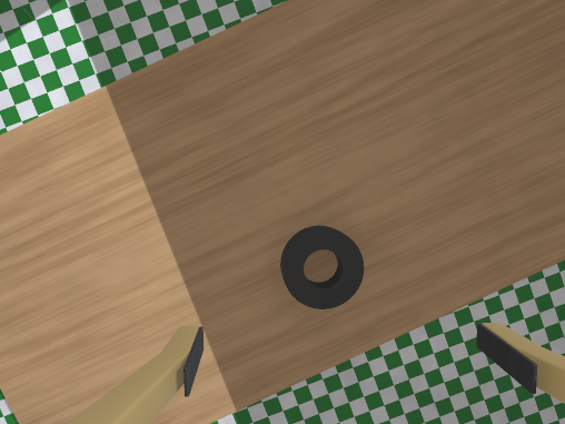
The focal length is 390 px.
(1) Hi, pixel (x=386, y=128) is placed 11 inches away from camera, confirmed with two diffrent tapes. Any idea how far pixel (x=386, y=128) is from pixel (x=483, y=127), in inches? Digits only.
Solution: 2.7
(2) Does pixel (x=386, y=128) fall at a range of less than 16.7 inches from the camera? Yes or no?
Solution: Yes
